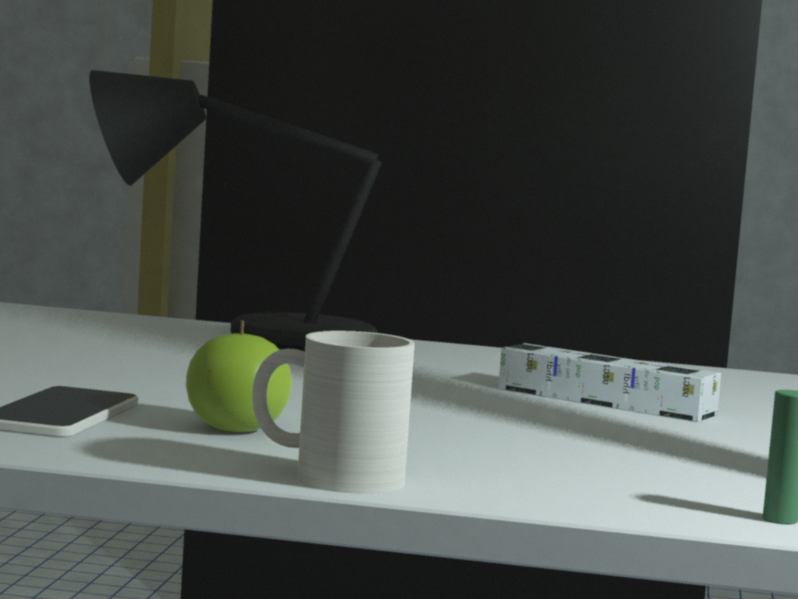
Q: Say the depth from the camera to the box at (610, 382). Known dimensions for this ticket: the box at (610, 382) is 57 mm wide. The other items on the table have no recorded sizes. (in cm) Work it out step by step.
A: Physical size = 5.7 cm (from the question)
Opposite edges: (605, 406), (612, 356)
Apparent size = √((612 - 605)² + (406 - 356)²) = 50 px
Focal length ≈ 1830 px
Distance = focal length · physical size / apparent size = 1830 · 5.7 / 50 = 208.6 cm
